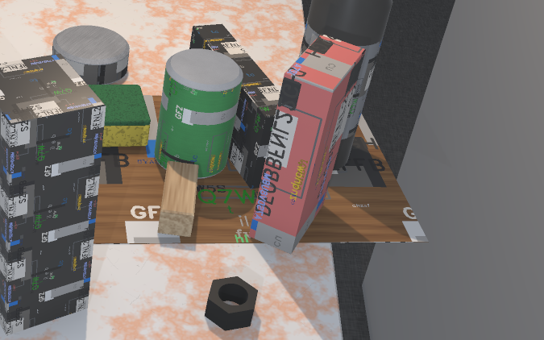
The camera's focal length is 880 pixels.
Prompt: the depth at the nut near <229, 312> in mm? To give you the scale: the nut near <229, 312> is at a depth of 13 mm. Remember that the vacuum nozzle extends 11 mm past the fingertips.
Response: I think there's been a mix-up: it looks like 706 mm, not 13 mm.

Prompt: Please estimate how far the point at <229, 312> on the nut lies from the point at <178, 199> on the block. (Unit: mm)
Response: 134 mm

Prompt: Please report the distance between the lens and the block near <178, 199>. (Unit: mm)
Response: 795 mm

